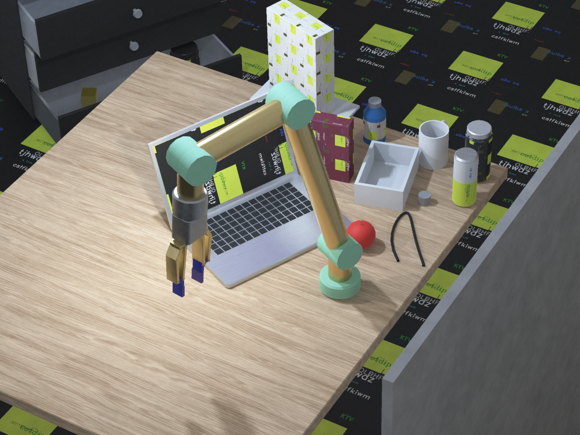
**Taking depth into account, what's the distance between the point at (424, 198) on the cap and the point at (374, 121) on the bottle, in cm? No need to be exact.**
25 cm

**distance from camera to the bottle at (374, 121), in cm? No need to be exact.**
396 cm

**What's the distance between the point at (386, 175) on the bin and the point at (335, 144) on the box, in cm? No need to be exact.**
16 cm

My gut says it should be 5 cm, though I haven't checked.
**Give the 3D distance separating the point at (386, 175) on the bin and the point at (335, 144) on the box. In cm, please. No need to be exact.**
16 cm

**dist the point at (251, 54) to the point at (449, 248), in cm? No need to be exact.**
184 cm

